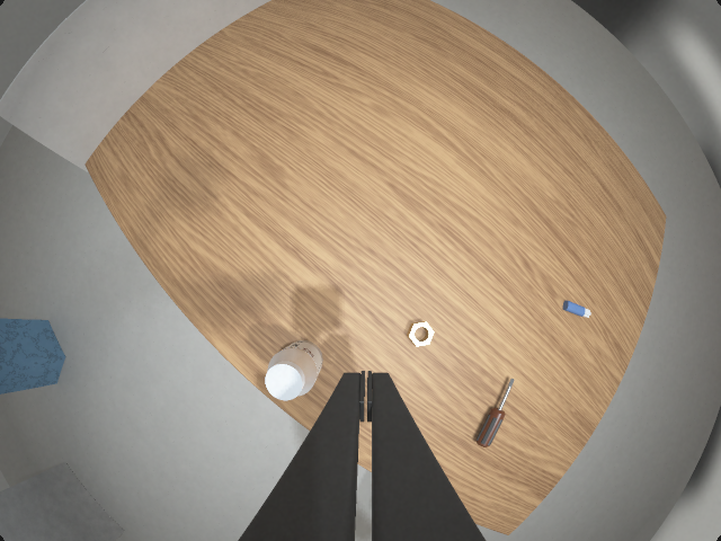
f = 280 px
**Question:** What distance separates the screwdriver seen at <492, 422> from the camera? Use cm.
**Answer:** 27.9 cm or so.

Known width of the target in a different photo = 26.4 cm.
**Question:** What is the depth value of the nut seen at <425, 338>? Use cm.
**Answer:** It's 30.2 cm away.

